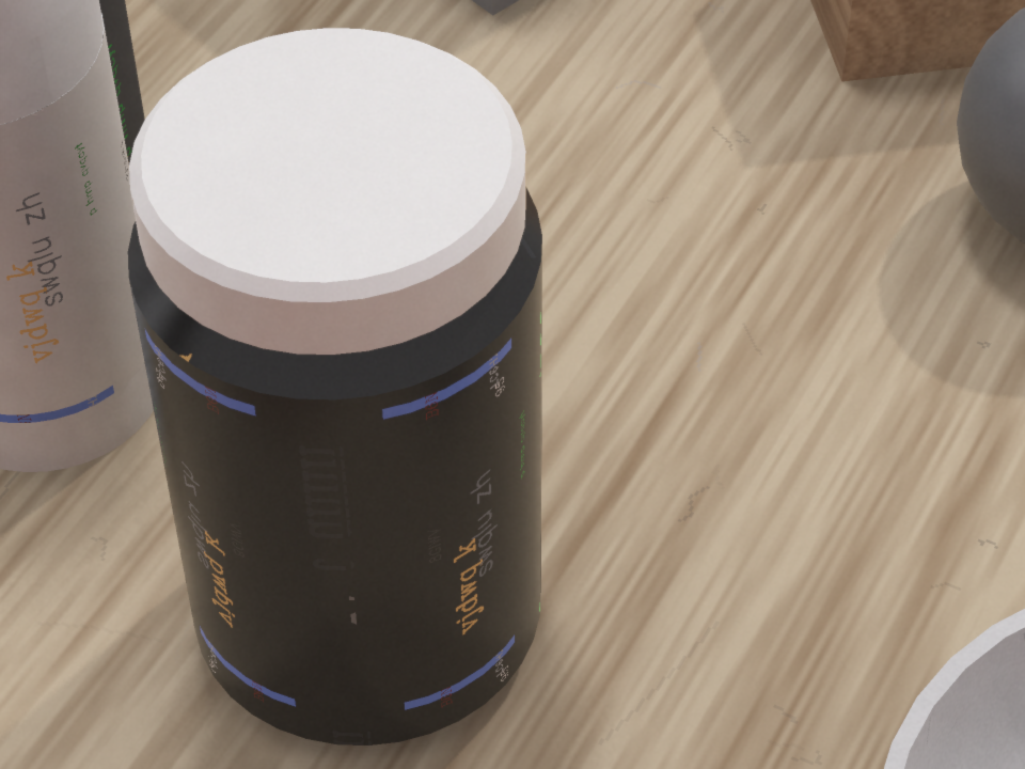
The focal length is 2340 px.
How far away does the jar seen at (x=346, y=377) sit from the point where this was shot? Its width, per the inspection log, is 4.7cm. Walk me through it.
True size: about 4.7 cm (your figure)
Edges: (150, 386), (541, 386)
Size in the image = 541 - 150 = 391 px
Depth = focal length * true size / size in the image = 2340 * 4.7 / 391 = 28.1 cm
